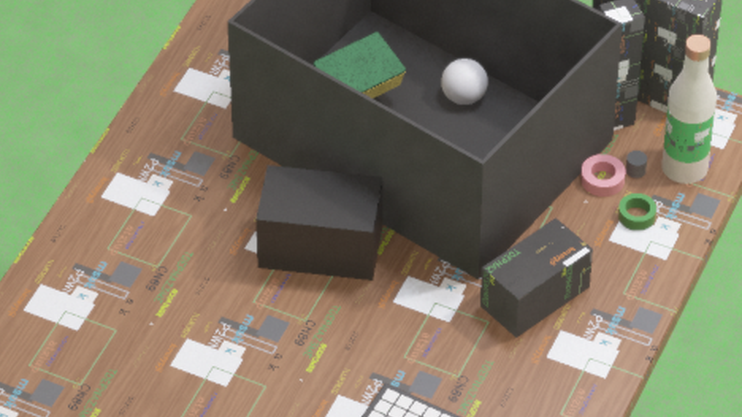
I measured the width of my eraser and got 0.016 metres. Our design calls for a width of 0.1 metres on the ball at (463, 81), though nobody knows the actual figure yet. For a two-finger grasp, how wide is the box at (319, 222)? ~0.15 metres
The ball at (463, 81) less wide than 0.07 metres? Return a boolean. true
